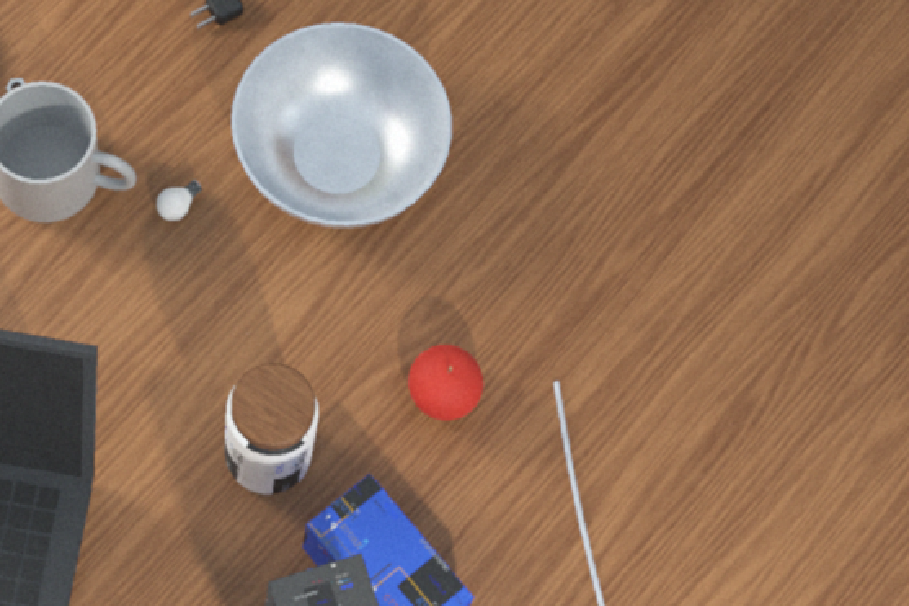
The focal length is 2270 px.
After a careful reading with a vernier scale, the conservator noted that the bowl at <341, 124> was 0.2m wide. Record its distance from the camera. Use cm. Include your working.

Physical size: about 20.0 cm (given)
Opposite edges: (265, 49), (415, 199)
Apparent size = sqrt((415 - 265)^2 + (199 - 49)^2) = 212 px
Distance from the camera = focal length * physical size / apparent size = 2270 * 20.0 / 212 = 214.2 cm
